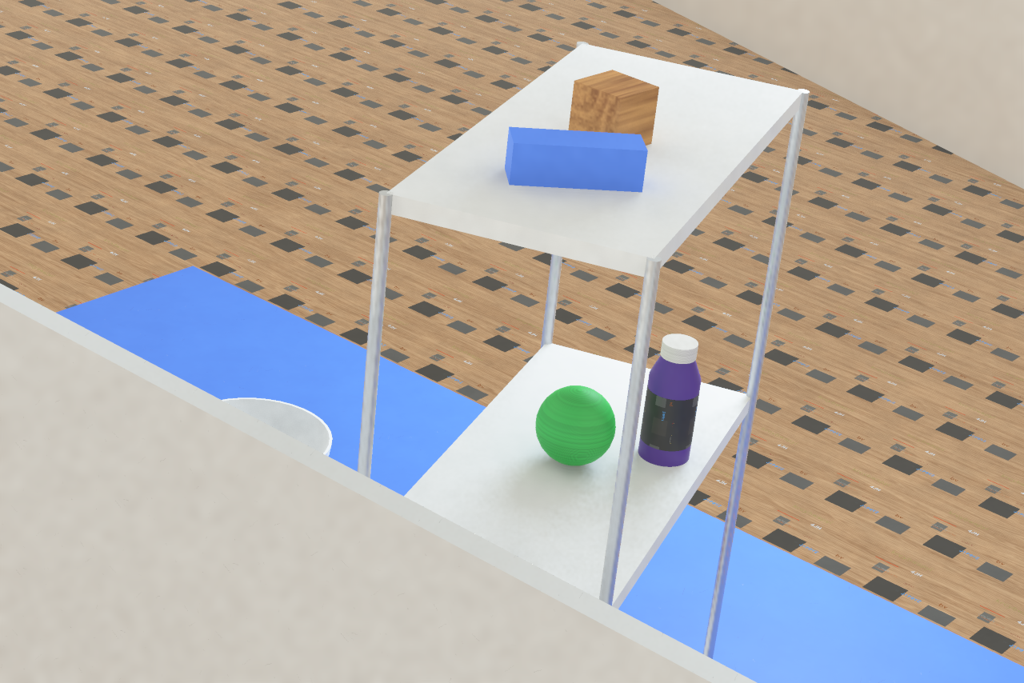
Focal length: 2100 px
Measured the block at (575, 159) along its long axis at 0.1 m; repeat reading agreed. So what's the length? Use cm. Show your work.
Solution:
Real size ≈ 10.0 cm, as given
No estimate is needed, so the answer is 10.0 cm.
